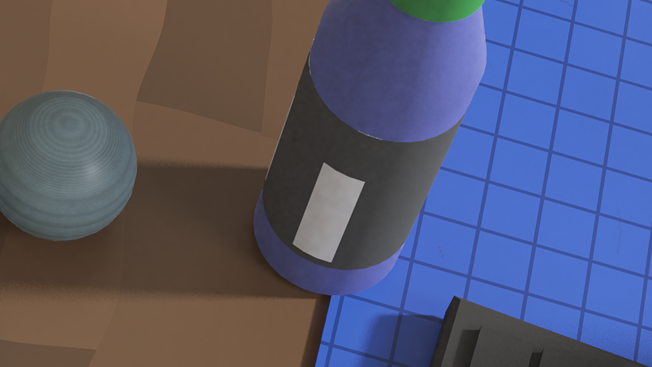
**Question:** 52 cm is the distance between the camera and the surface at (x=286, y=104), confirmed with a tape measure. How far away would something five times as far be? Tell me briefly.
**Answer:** It works out to 260 cm.

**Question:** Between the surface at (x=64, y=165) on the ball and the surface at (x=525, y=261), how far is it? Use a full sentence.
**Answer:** Measured point to point, the surface at (x=64, y=165) on the ball and the surface at (x=525, y=261) are 11.5 cm apart.

